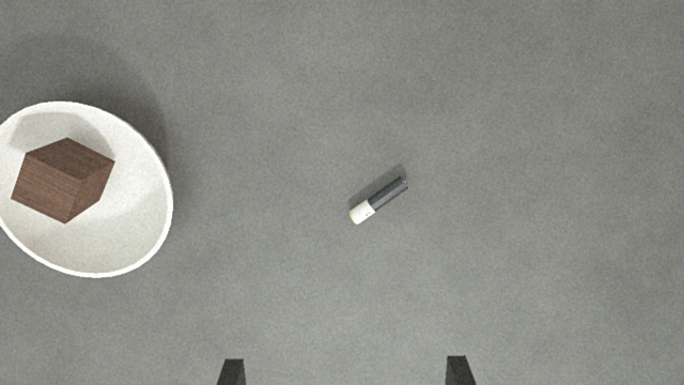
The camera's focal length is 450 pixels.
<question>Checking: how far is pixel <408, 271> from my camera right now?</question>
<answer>13.3 in</answer>
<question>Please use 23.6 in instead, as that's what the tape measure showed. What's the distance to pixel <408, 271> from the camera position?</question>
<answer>23.6 in</answer>
